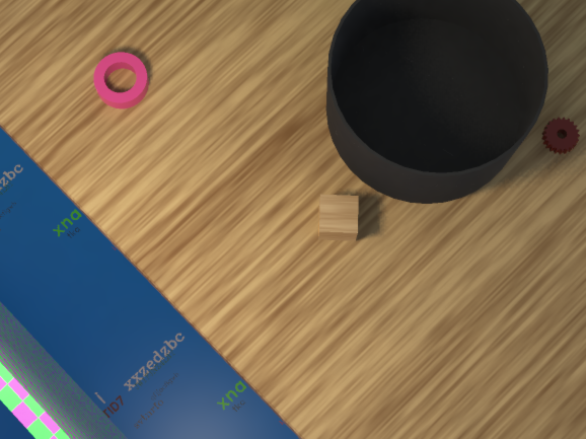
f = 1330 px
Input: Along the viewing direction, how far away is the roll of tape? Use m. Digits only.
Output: 1.31
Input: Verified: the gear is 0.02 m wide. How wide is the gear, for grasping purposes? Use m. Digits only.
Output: 0.02
